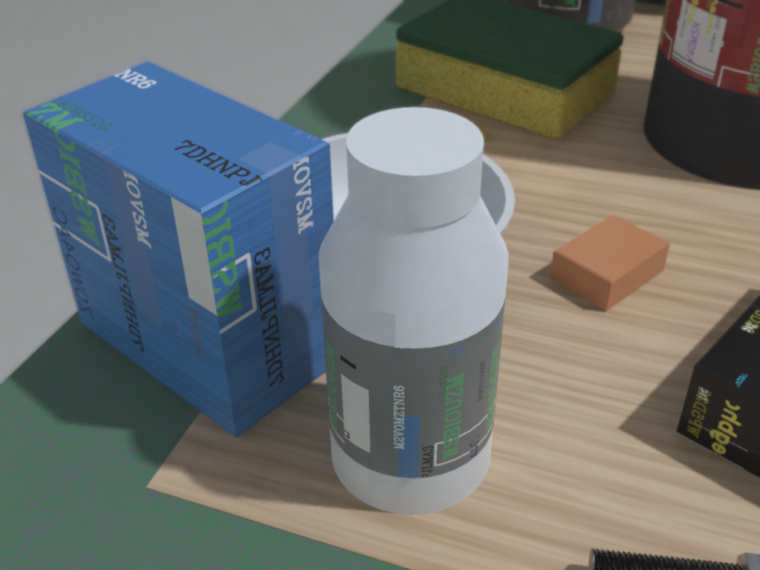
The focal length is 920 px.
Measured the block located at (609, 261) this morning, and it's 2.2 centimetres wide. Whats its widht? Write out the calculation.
Actual size = 2.2 cm (given)
So the width is 2.2 cm.
